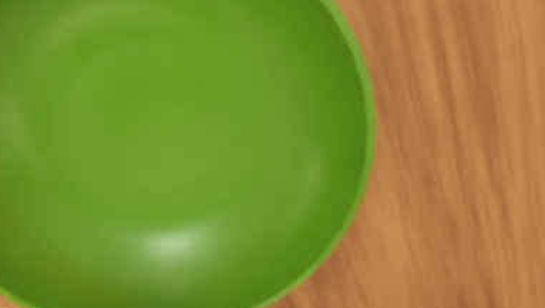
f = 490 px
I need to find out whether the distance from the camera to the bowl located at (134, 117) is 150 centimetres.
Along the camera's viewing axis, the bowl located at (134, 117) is 19.2 centimetres out.
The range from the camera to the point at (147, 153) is 19.9 centimetres.
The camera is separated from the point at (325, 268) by 24.2 centimetres.
